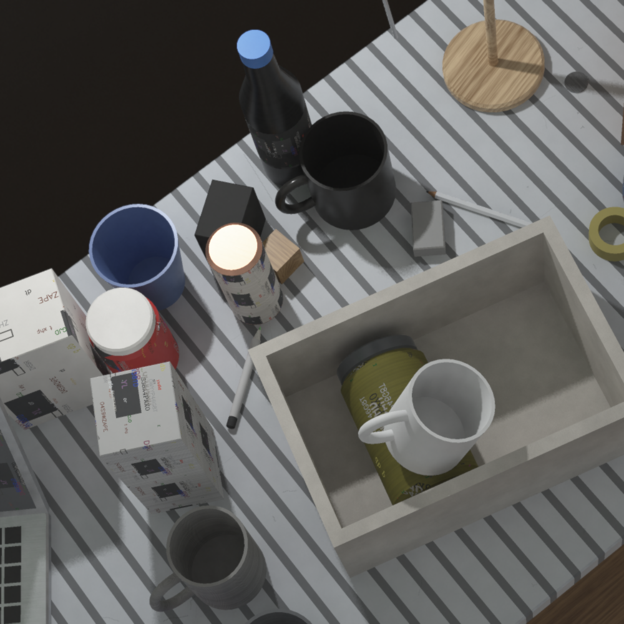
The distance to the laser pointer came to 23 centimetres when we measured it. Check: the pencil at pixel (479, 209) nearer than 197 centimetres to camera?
yes

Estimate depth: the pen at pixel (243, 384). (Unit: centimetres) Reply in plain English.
Seen from the camera, the pen at pixel (243, 384) lies at a depth of 160 centimetres.

